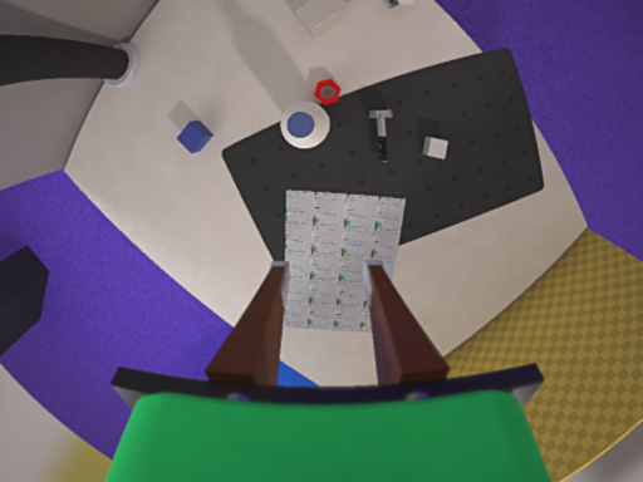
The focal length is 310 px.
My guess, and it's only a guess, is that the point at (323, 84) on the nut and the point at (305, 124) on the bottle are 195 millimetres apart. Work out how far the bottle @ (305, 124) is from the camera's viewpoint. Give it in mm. 318 millimetres
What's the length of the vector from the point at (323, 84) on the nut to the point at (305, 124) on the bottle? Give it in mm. 170 millimetres
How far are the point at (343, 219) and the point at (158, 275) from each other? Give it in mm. 1212 millimetres
